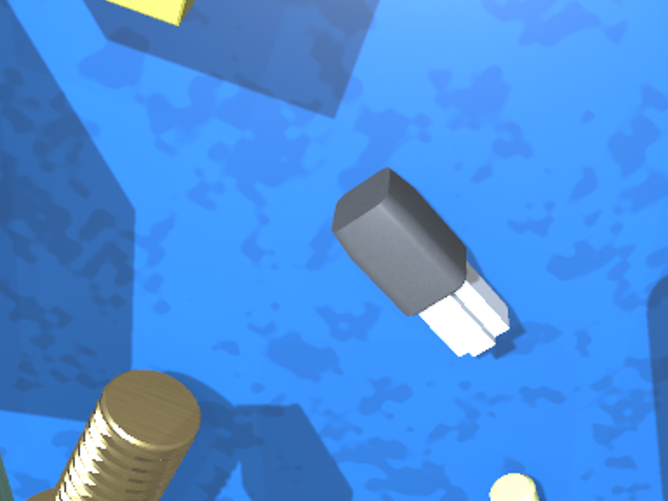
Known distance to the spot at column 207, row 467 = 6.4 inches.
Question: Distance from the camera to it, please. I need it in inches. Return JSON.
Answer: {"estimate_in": 6.4}

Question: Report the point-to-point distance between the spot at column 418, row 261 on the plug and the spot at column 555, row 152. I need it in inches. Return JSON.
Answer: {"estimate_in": 0.9}

